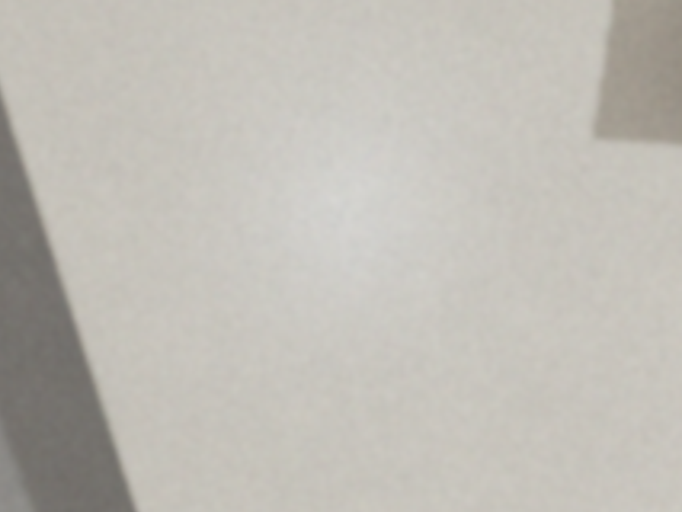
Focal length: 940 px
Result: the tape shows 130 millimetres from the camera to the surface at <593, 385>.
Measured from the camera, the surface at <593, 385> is 130 millimetres away.
